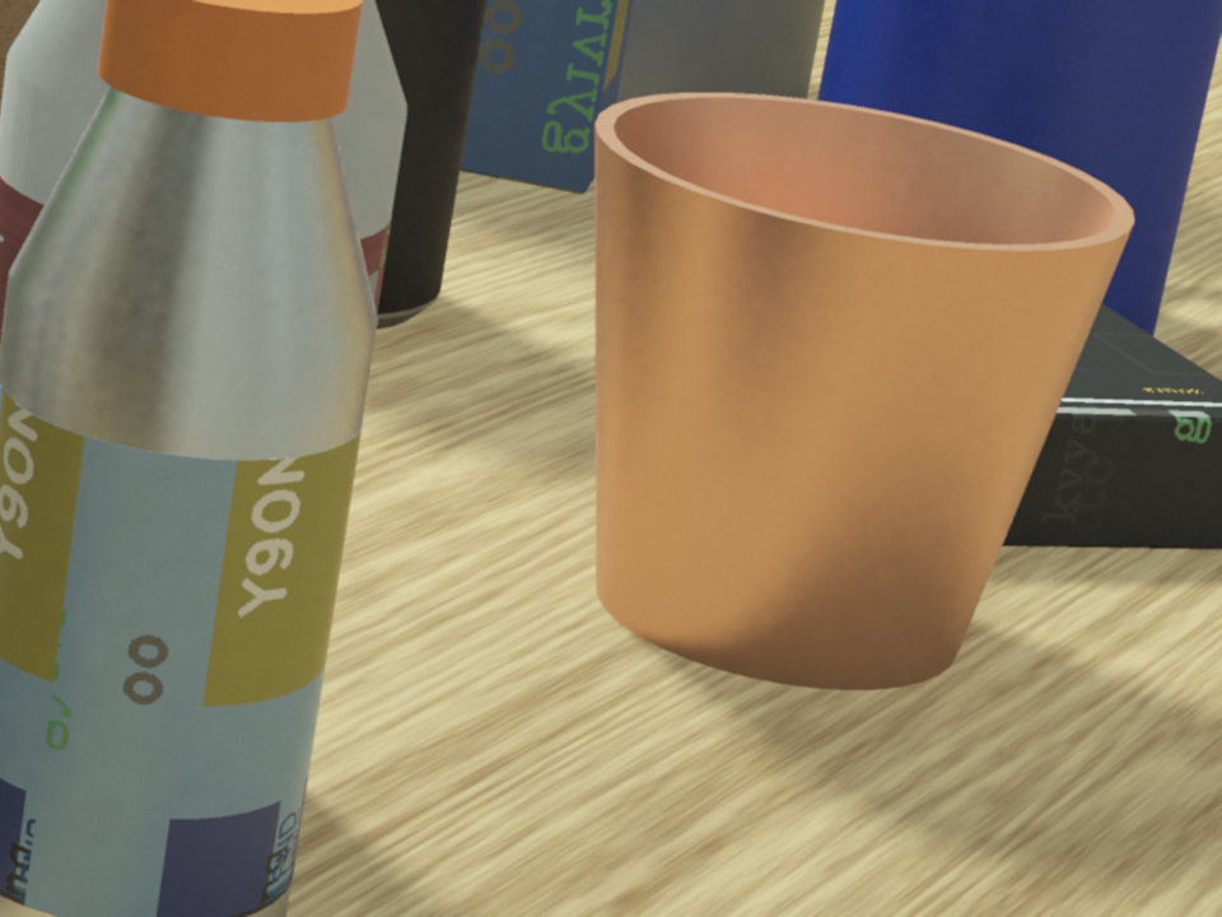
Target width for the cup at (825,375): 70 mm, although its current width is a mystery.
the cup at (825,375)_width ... 74 mm
